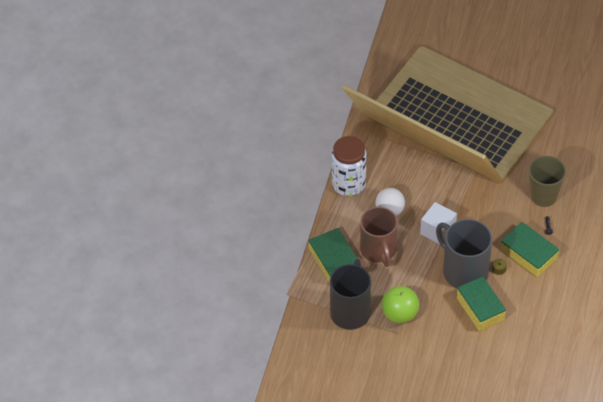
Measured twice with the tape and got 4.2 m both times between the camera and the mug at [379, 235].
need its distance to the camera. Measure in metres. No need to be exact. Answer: 4.2 m
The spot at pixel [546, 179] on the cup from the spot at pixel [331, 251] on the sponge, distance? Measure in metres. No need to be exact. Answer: approx. 0.5 m
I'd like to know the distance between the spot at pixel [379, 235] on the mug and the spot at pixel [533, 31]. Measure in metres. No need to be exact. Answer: approx. 0.6 m
